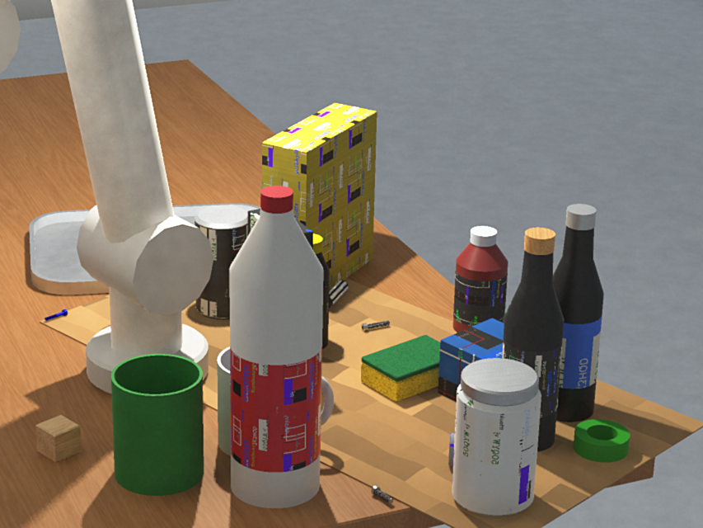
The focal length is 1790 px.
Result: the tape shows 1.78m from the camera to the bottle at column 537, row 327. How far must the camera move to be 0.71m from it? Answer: 1.07m
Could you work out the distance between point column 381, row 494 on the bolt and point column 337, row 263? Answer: 0.51m
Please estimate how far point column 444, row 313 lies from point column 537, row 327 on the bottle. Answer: 0.37m
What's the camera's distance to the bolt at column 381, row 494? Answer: 1.74m
